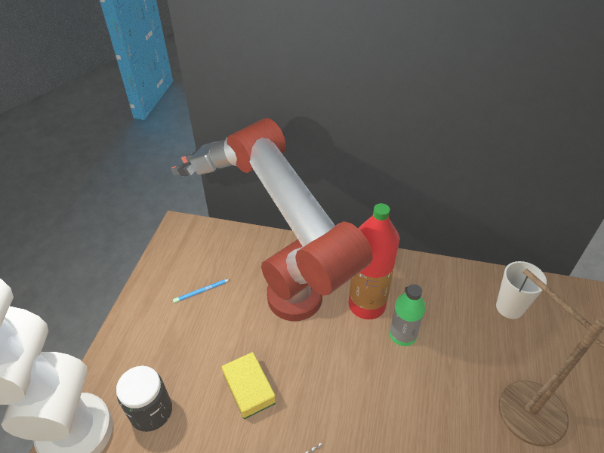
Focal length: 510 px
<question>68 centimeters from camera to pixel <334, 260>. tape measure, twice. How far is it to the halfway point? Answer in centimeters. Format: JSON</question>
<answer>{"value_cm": 34}</answer>
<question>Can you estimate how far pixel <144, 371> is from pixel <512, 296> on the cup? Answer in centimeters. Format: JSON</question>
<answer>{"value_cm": 50.9}</answer>
